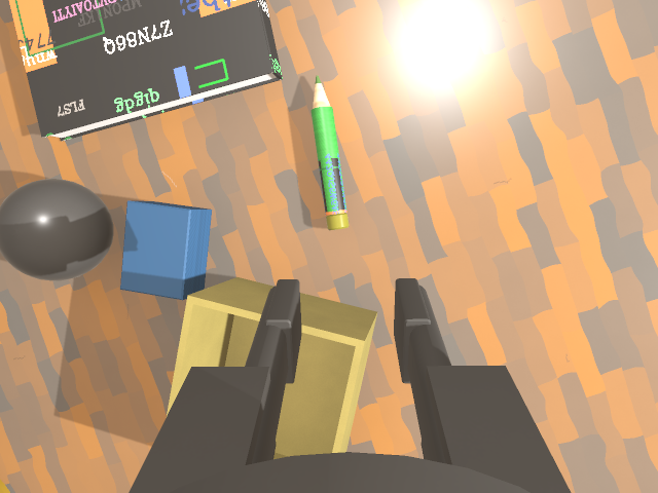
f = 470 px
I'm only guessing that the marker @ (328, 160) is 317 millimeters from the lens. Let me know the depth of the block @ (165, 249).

The depth of the block @ (165, 249) is 300 millimeters.

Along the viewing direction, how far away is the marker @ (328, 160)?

Measured from the camera, the marker @ (328, 160) is 292 millimeters away.

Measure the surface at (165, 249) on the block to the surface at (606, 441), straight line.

The vector from the surface at (165, 249) on the block to the surface at (606, 441) has a length of 301 millimeters.

